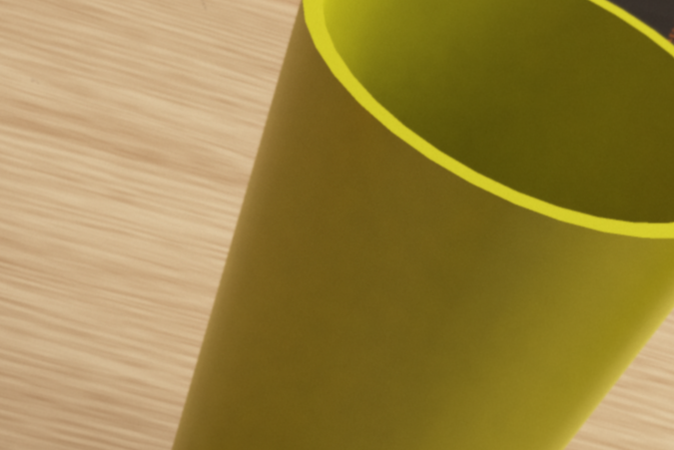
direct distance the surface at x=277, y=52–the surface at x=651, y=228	9 inches
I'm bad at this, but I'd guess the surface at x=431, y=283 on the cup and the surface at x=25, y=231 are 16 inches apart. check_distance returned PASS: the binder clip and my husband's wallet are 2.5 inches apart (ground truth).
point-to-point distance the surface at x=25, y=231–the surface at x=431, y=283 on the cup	6 inches
